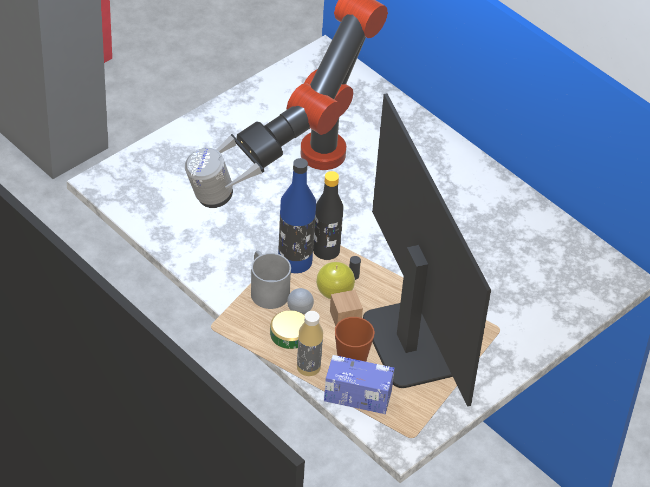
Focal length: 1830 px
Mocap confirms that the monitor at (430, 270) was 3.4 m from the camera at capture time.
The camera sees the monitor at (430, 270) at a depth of 3.4 m.
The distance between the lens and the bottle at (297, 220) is 3.6 m.
